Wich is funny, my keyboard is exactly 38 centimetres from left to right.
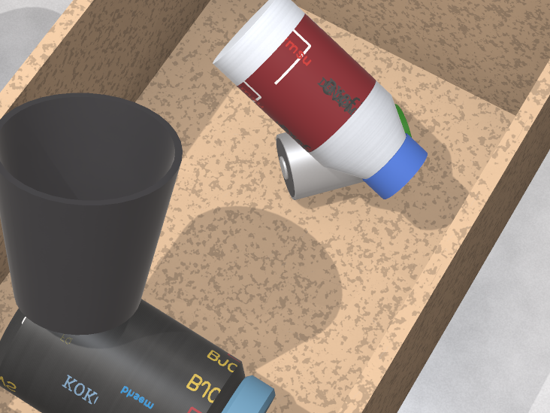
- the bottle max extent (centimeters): 10.4
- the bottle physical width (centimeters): 4.5
